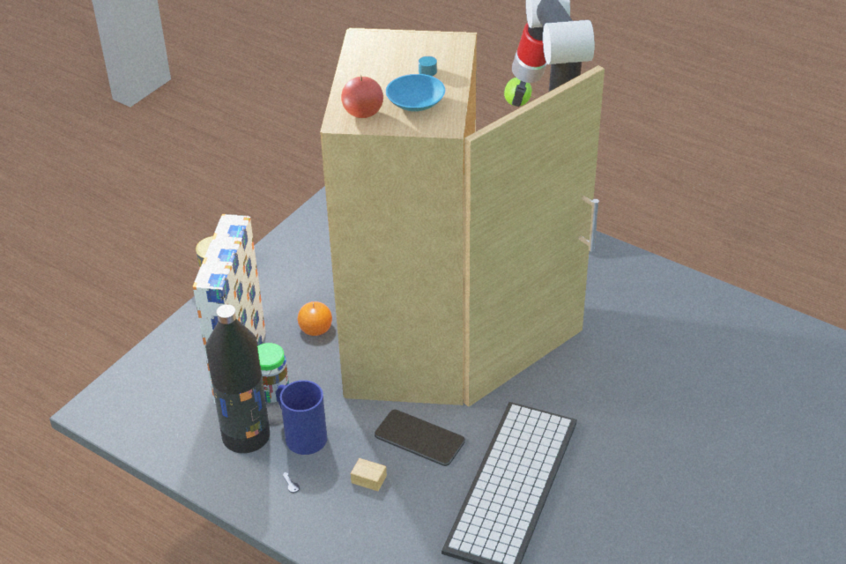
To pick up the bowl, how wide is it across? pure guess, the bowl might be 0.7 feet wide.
Edge to edge, the bowl spans 0.3 feet.
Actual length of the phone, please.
The longest visible dimension of the phone is 0.5 feet.
